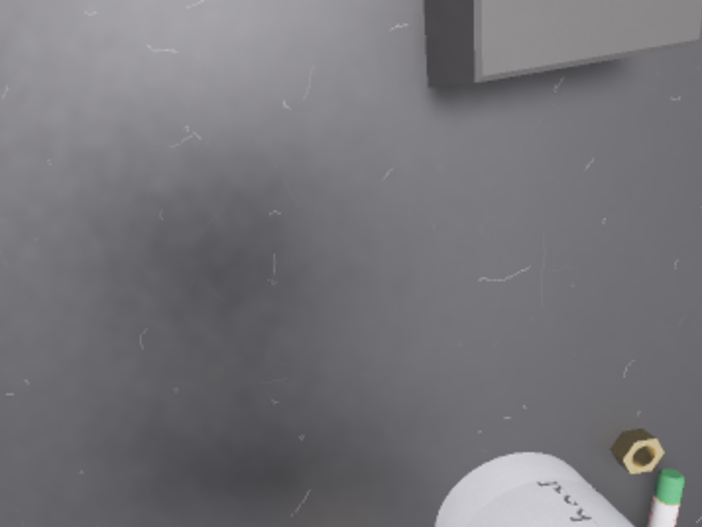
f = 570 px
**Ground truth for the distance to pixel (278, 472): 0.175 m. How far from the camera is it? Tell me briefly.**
The camera is separated from pixel (278, 472) by 0.175 m.

